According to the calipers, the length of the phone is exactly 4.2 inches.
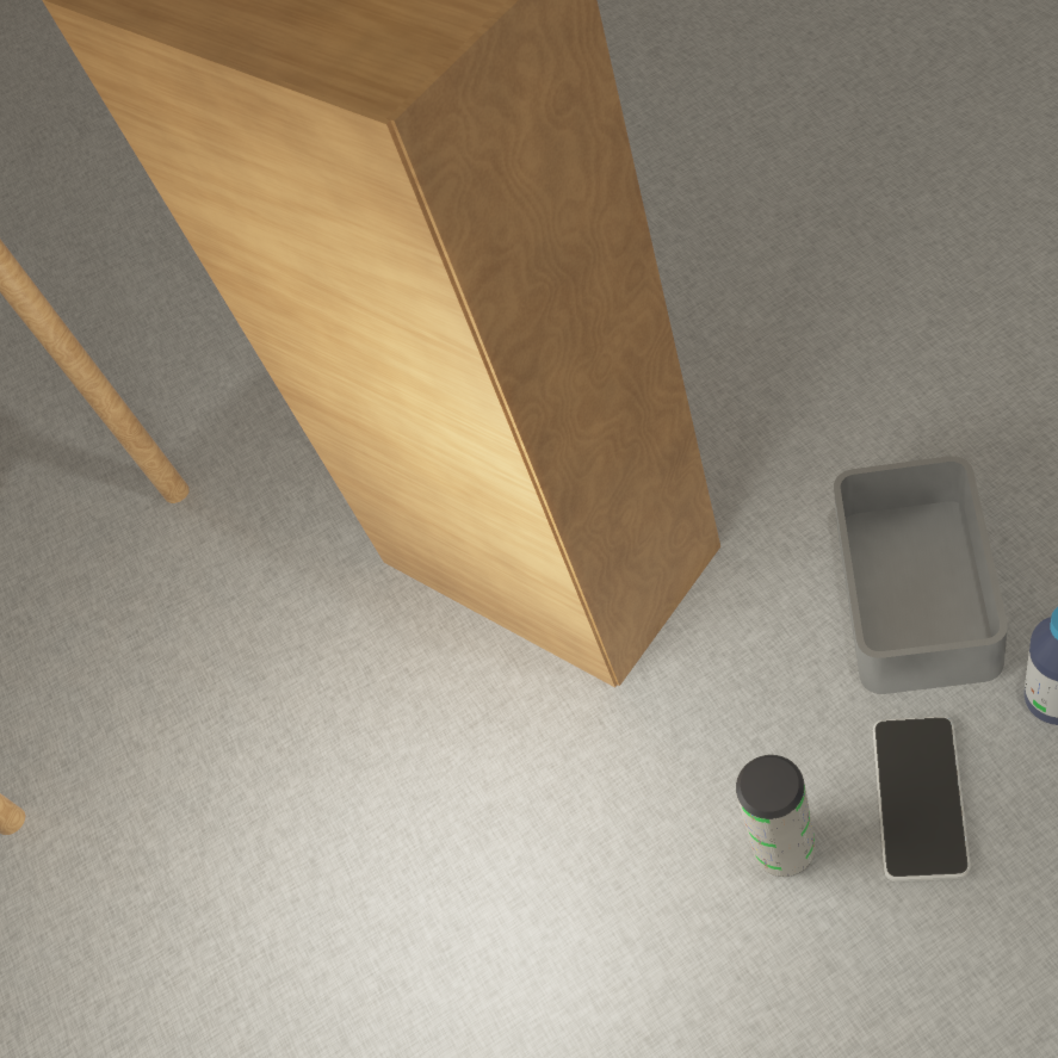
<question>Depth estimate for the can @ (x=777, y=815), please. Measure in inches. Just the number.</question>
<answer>30.4</answer>
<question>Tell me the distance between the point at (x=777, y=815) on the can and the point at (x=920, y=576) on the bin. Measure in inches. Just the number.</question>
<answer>9.9</answer>
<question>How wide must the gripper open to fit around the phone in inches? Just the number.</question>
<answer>2</answer>
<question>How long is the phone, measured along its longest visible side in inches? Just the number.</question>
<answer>4.2</answer>
